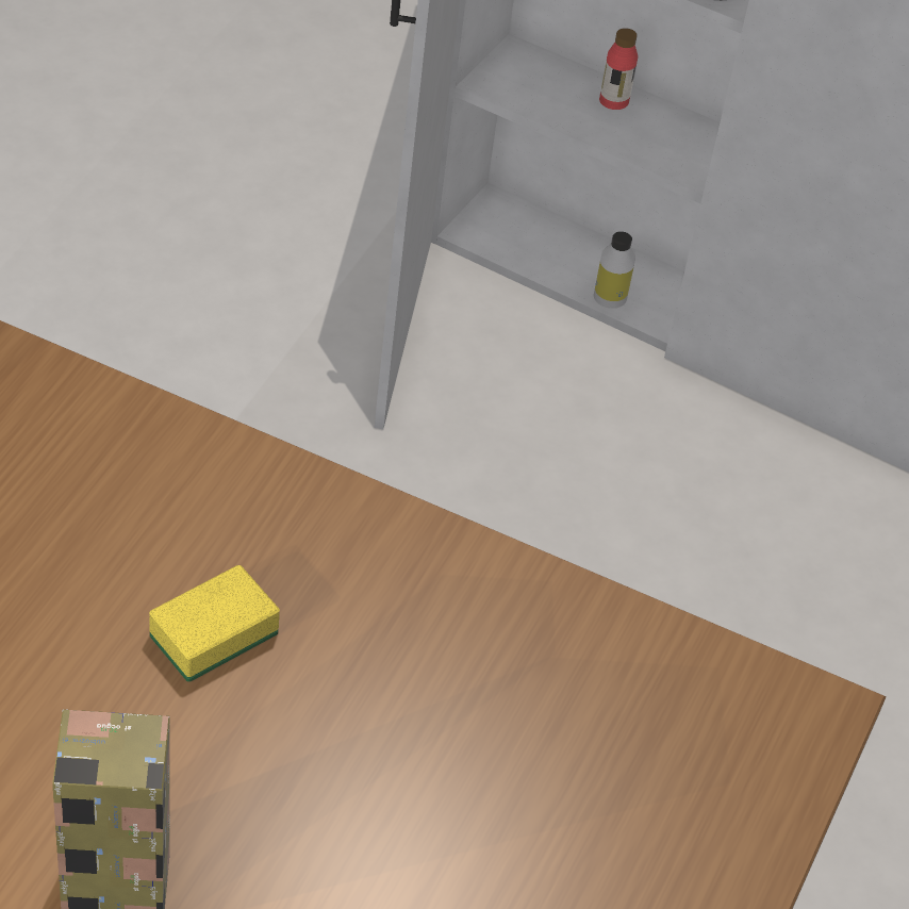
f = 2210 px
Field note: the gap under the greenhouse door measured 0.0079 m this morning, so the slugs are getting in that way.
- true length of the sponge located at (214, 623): 0.1 m
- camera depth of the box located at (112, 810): 1.59 m
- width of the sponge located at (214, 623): 0.07 m
